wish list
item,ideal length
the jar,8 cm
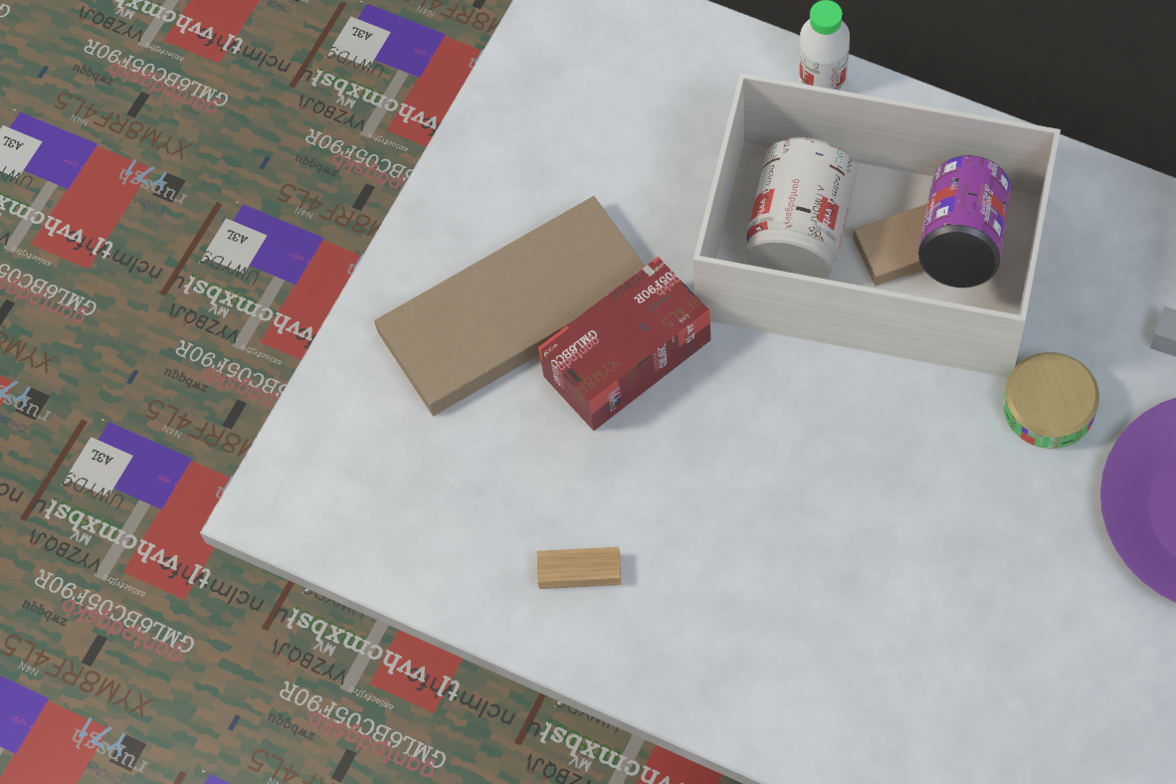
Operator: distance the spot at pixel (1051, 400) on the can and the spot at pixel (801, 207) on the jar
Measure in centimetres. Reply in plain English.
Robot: Somewhere around 29 cm.
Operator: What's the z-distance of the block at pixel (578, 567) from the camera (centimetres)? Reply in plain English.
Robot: The camera is 217 cm from the block at pixel (578, 567).
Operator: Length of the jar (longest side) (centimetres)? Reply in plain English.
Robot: I make the jar about 12 cm.
